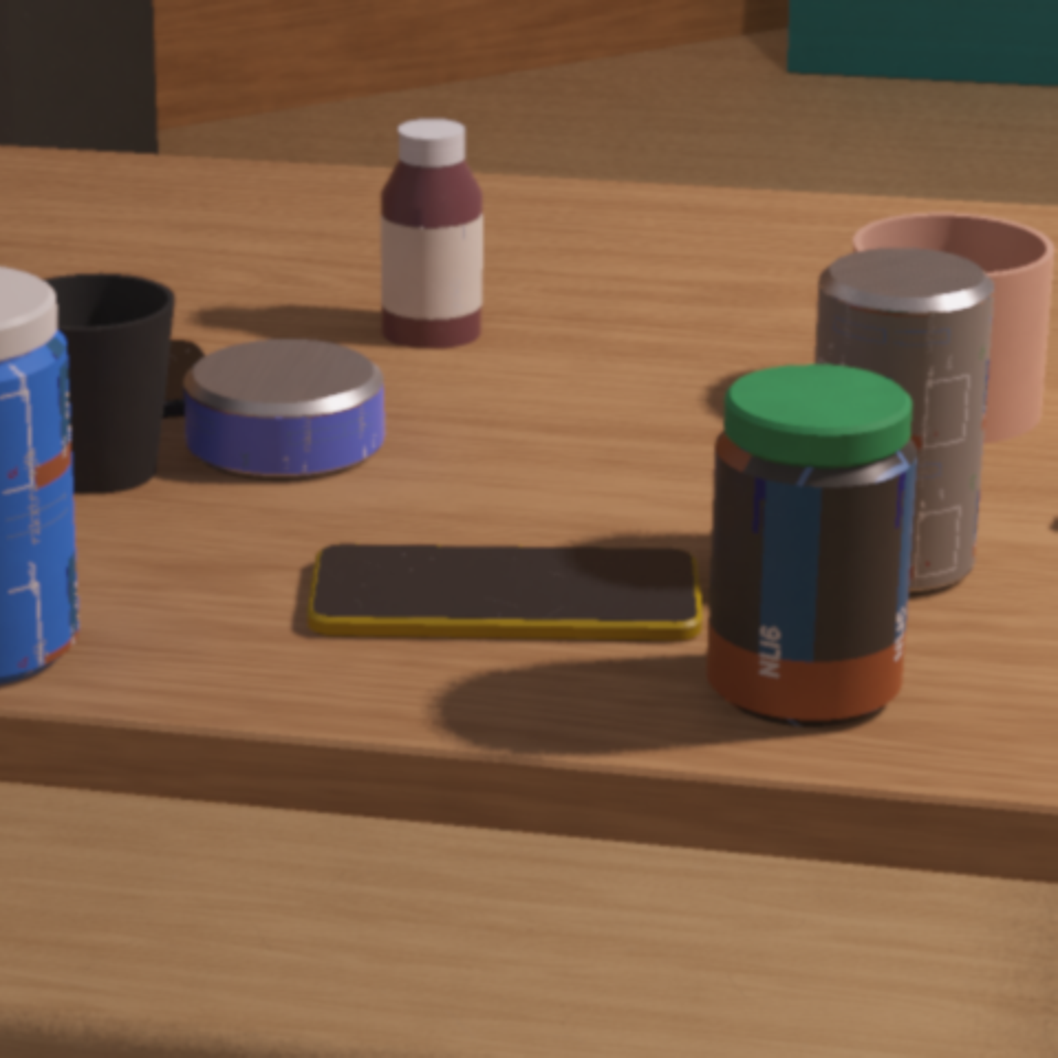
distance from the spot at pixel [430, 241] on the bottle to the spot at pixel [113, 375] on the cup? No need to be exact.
0.2 m

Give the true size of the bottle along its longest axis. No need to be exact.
0.1 m

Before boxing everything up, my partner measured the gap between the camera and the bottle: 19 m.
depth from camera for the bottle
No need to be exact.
That 19 m doesn't fit this picture. I'd estimate 1.5 m.

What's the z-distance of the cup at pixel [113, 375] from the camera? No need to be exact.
1.4 m

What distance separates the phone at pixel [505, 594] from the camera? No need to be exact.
1.3 m

